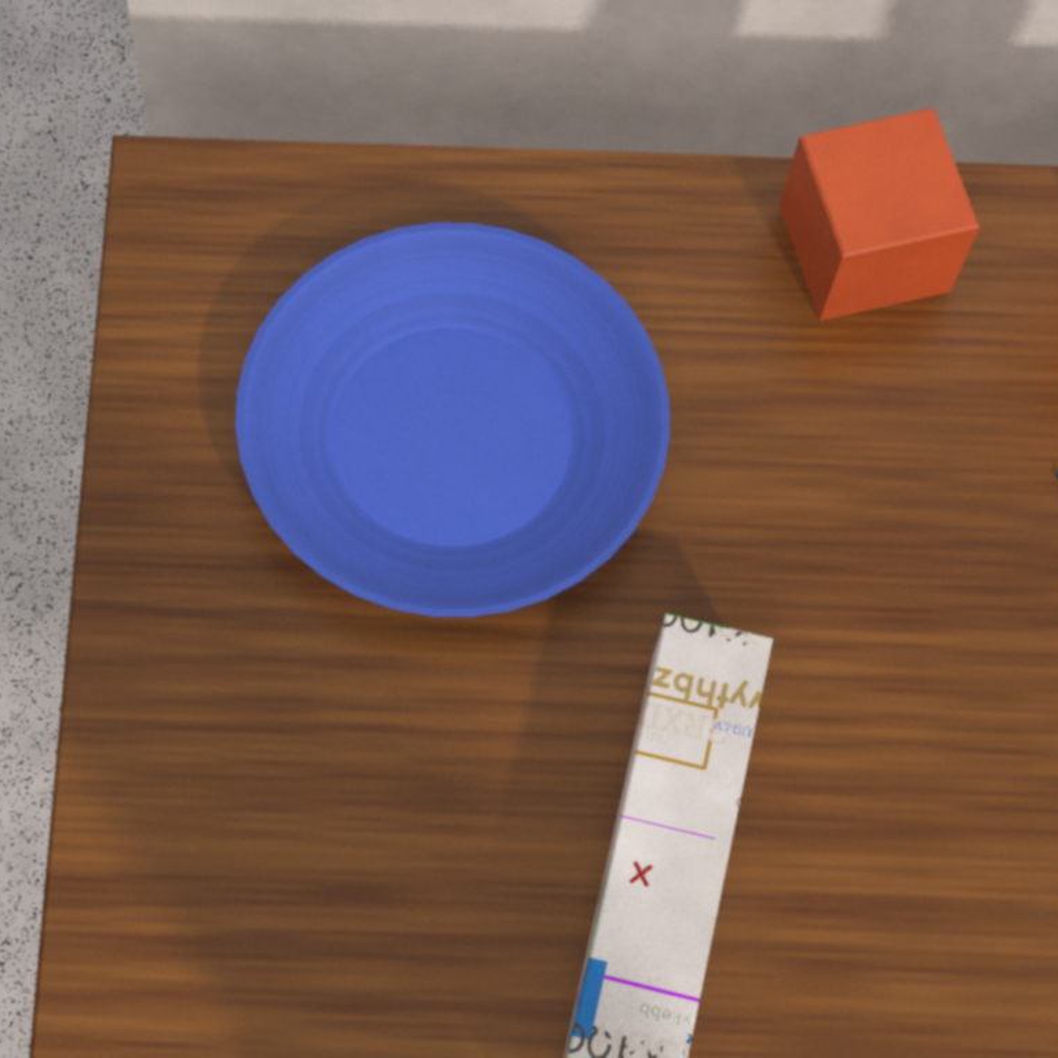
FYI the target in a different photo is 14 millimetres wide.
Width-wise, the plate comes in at 162 millimetres.
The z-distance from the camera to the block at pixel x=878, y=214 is 917 millimetres.
